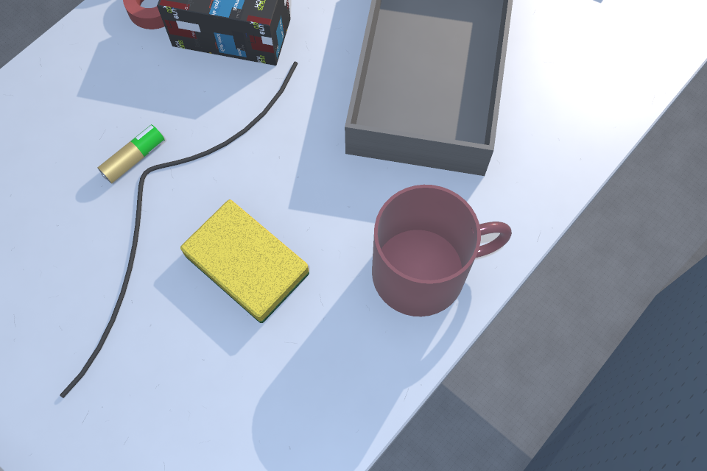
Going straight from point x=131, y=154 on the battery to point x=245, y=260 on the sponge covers 6.6 in.
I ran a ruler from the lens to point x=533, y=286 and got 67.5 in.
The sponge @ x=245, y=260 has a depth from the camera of 27.9 in.
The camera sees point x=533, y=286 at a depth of 67.5 in.
